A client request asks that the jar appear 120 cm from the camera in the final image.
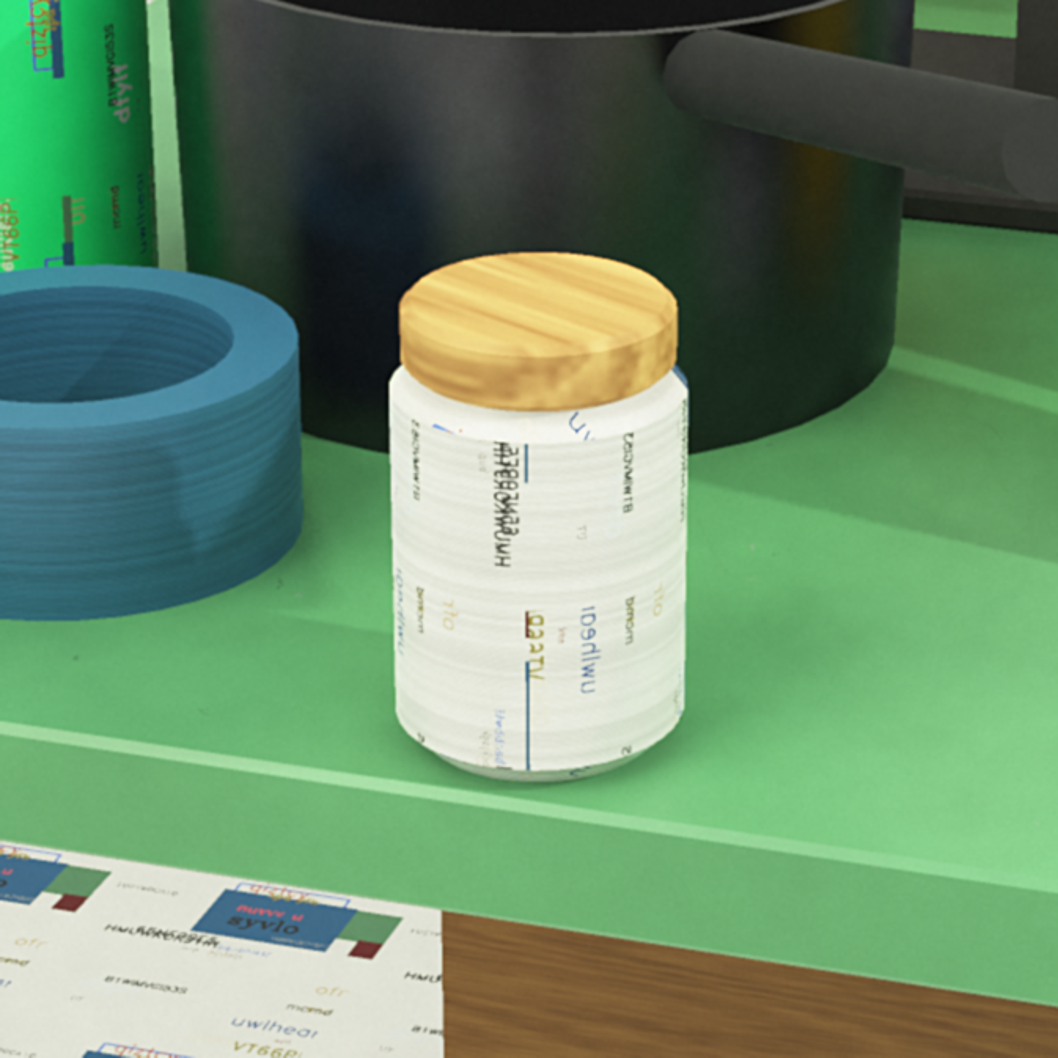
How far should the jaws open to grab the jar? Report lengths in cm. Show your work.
Depth: about 78.4 cm
Edges: (392, 517), (686, 517)
Size in the image = 686 - 392 = 294 px
Focal length: about 3720 px
Actual size = depth * size in the image / focal length = 78.4 * 294 / 3720 = 6.2 cm
